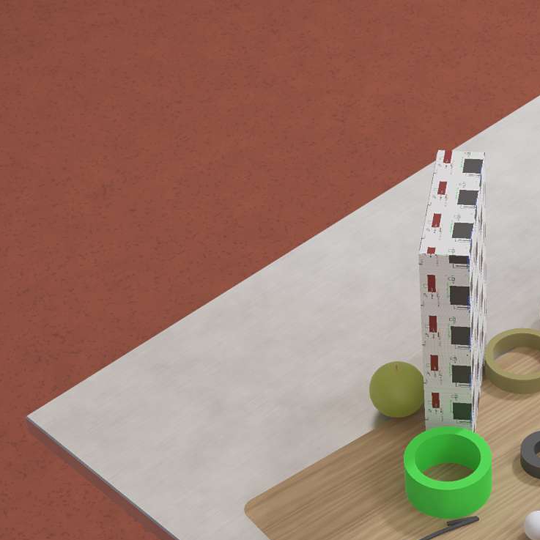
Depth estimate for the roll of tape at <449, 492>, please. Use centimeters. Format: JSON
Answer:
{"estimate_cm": 198}
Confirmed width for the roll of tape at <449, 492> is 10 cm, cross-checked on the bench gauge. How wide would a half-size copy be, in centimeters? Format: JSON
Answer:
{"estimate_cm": 5}
